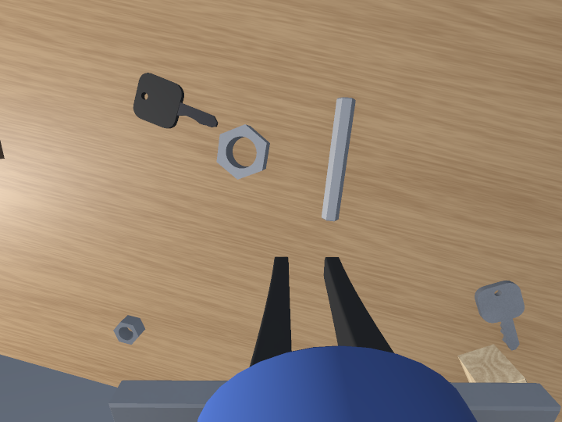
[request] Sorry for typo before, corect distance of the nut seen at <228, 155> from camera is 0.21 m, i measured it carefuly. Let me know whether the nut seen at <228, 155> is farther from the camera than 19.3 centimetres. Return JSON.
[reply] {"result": true}
